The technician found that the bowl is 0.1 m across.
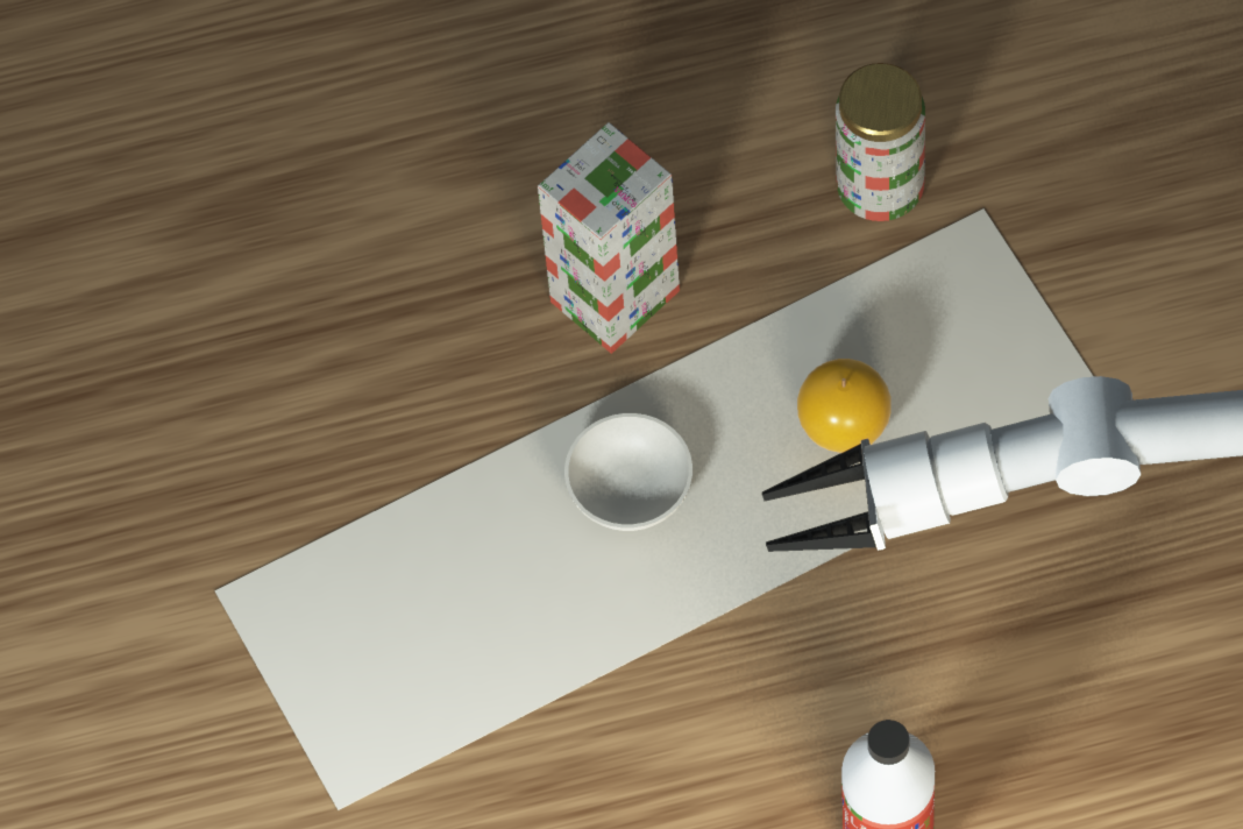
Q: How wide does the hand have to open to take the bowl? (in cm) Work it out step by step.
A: Physical size ≈ 10.0 cm (your figure)
So the width is 10.0 cm.
